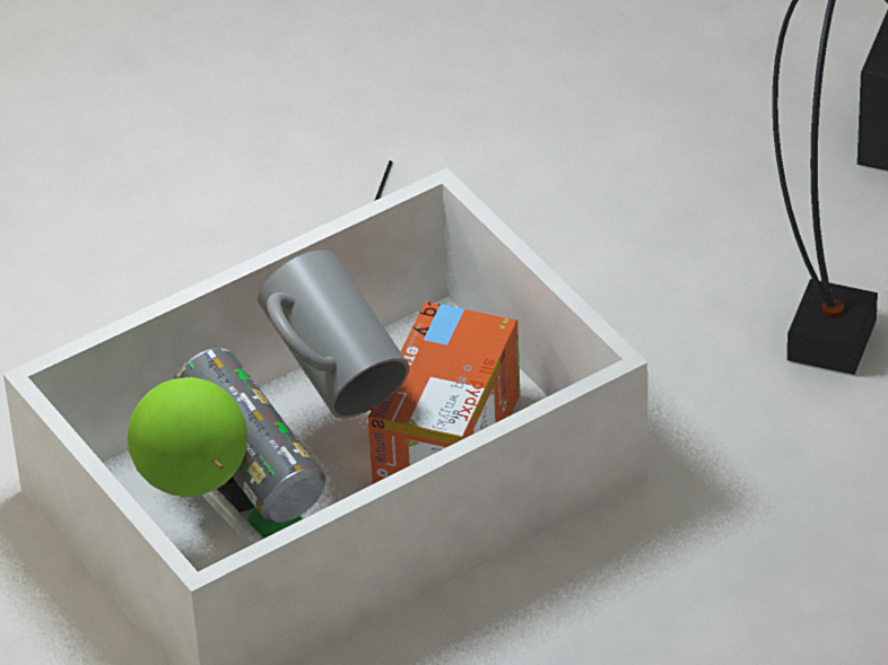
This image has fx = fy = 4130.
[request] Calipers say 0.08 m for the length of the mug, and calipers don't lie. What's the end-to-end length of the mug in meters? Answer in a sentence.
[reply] The longest visible dimension of the mug is 0.08 m.
